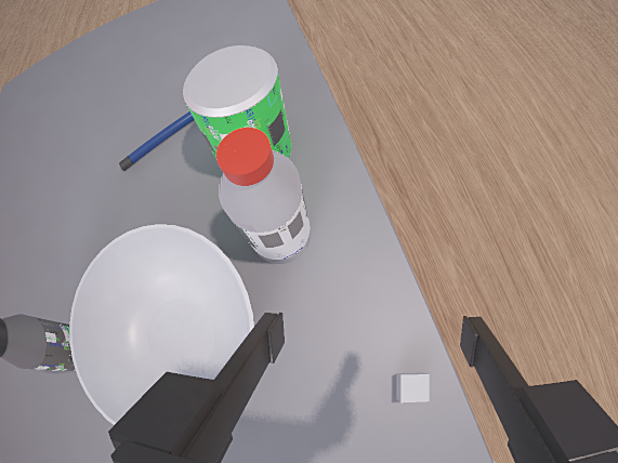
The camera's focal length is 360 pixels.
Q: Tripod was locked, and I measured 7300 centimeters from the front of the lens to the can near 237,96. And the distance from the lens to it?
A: 7300 centimeters can't be right. It looks like about 23.4 centimeters.
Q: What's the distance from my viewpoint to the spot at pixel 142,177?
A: Around 34.9 centimeters.
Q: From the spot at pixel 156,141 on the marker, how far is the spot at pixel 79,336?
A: Around 21 centimeters.
